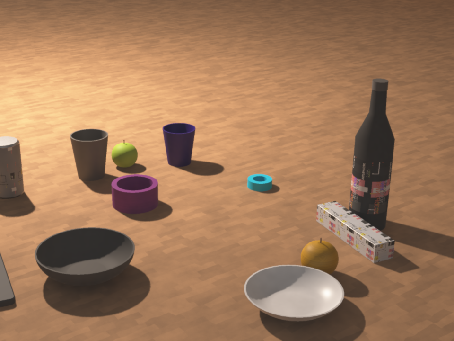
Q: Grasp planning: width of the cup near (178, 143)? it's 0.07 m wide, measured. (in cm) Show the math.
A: Real span ≈ 7.0 cm (as stated)
So the width is 7.0 cm.
